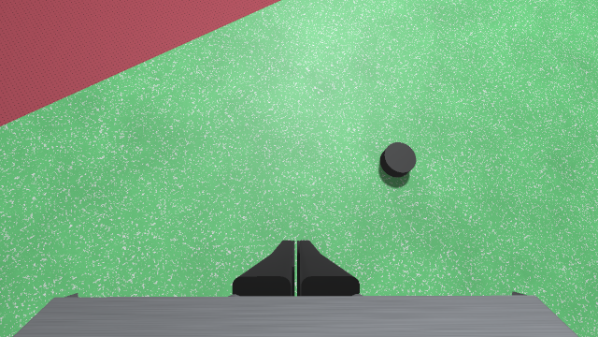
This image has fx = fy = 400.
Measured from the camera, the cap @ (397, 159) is 37.3 cm away.
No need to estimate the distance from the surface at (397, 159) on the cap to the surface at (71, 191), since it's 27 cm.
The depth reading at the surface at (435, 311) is 9.1 cm.
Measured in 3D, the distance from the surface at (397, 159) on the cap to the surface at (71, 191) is 27 cm.
